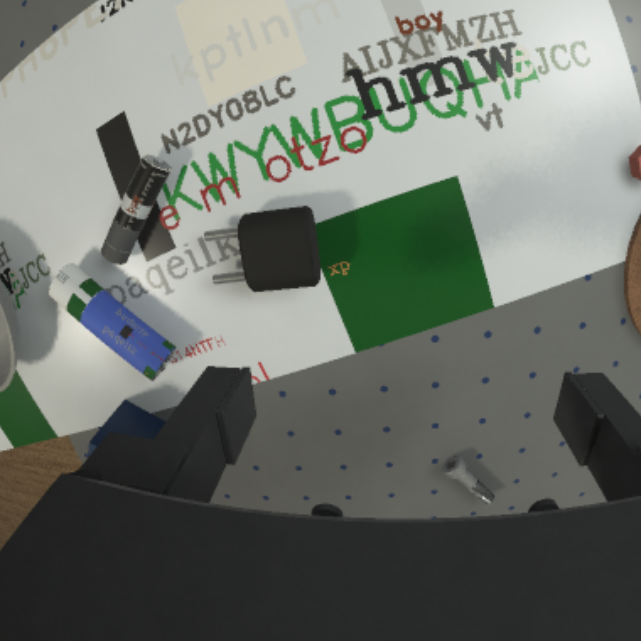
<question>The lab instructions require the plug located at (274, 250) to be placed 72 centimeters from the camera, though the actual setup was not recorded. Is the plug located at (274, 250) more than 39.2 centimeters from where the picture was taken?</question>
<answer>nope</answer>
